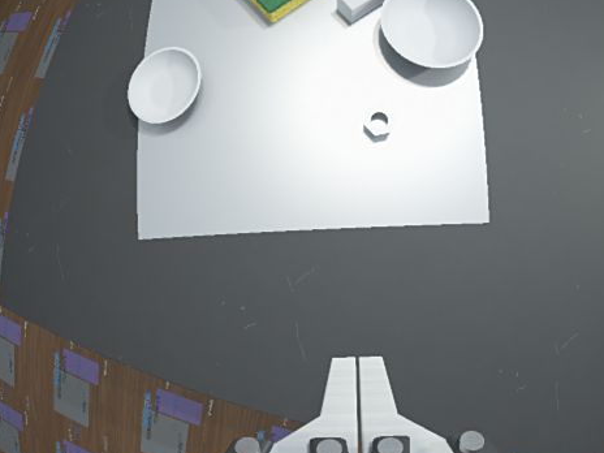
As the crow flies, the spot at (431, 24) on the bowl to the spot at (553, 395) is 41cm.
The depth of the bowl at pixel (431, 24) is 35cm.
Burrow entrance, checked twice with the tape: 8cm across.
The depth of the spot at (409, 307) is 35cm.
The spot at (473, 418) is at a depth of 34cm.
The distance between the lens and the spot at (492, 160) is 34cm.
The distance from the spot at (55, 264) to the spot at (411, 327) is 39cm.
